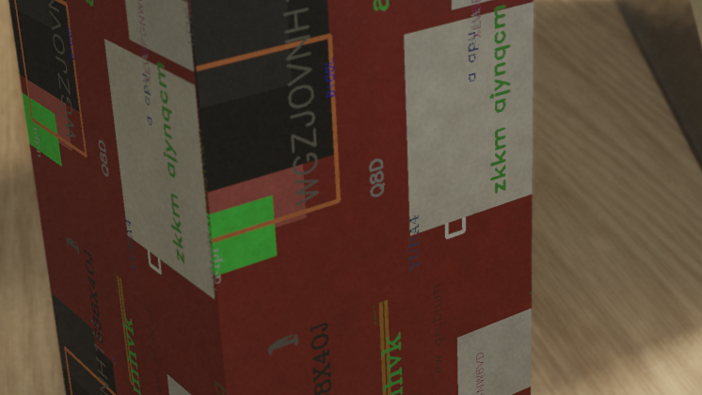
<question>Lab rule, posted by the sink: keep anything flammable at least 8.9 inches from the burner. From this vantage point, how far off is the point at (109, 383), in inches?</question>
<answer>11.2</answer>
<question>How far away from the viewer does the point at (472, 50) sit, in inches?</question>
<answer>9.6</answer>
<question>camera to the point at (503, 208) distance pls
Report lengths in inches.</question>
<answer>10.2</answer>
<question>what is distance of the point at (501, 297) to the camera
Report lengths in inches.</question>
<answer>10.5</answer>
